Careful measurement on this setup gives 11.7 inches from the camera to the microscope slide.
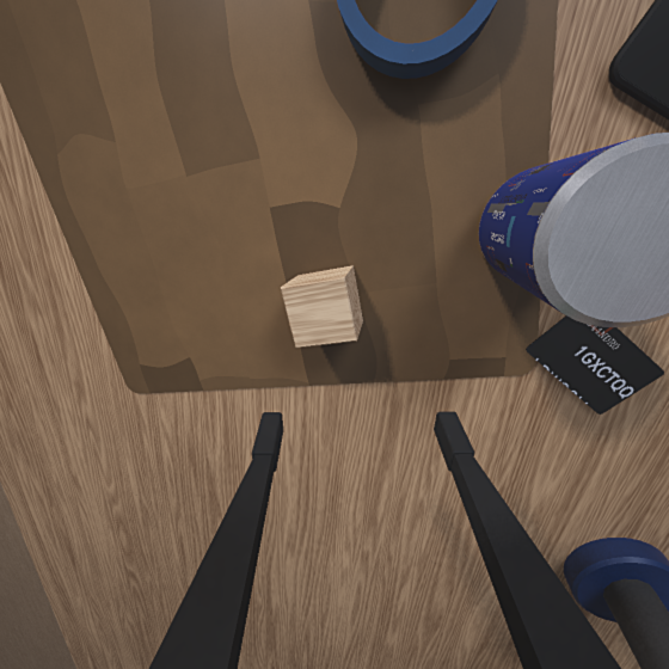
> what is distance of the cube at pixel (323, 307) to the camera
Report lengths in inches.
The depth is 8.9 inches.
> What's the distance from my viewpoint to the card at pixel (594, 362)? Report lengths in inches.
About 9.9 inches.
